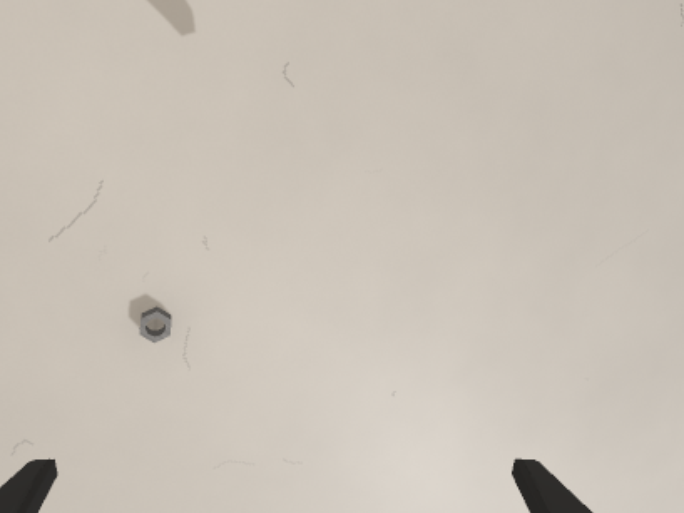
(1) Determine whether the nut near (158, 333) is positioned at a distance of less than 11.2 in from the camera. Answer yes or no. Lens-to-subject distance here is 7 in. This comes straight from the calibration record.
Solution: Yes
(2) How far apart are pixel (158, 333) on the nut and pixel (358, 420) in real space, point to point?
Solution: 3.4 in
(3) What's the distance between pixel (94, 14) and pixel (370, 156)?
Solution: 3.7 in
